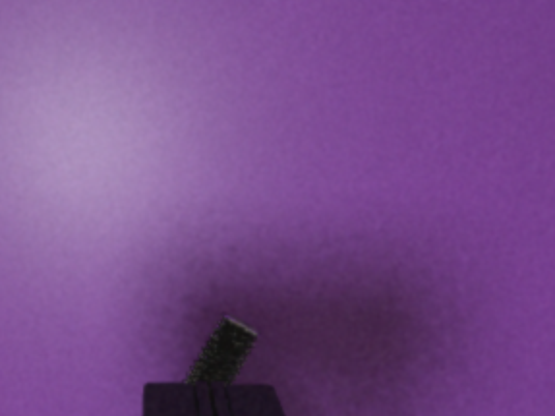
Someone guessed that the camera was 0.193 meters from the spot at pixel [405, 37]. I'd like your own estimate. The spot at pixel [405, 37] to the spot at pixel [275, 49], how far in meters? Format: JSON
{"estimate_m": 0.032}

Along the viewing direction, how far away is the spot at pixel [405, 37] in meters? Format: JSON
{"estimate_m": 0.164}

